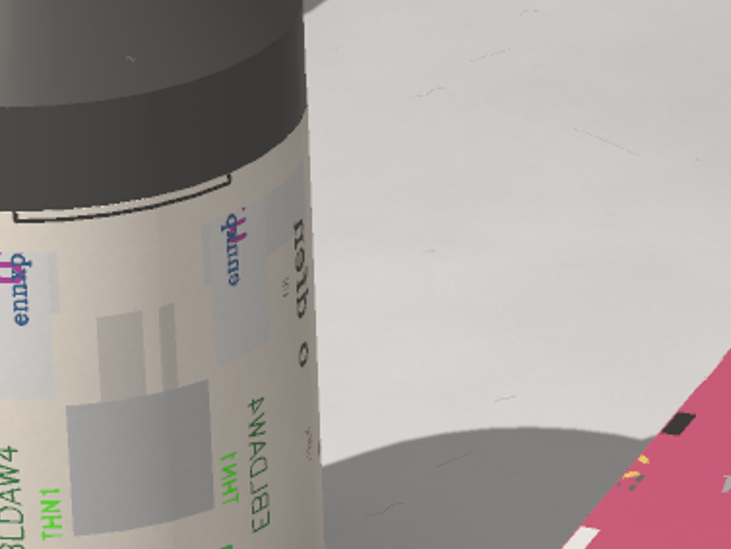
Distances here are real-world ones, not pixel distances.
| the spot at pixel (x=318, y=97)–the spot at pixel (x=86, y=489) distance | 23.9 cm |
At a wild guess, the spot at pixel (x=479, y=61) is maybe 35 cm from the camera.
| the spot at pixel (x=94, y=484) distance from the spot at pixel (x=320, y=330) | 15.1 cm |
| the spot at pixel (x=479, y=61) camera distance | 95 cm |
